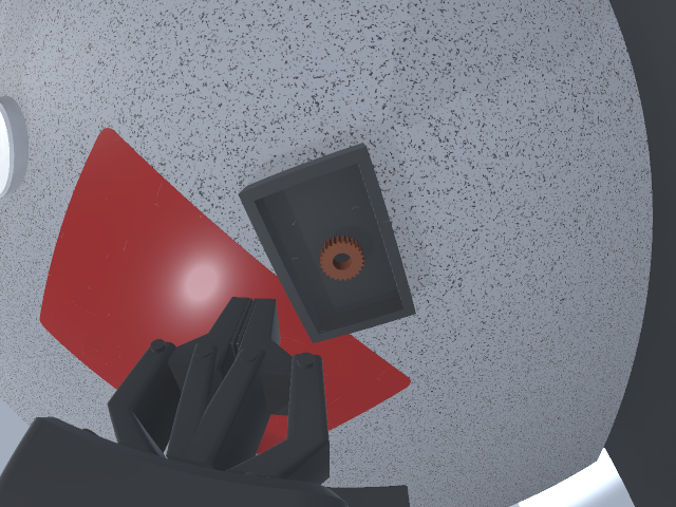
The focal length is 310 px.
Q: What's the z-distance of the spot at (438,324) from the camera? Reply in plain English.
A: The spot at (438,324) sits 9.1 inches from the camera.
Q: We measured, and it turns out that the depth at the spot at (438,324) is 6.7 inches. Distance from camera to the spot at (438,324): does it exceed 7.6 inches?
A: No.
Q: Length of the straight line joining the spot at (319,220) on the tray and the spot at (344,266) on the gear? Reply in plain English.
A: The Euclidean distance from the spot at (319,220) on the tray to the spot at (344,266) on the gear measures 1 inch.
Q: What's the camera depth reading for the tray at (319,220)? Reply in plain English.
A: The camera is separated from the tray at (319,220) by 5.5 inches.
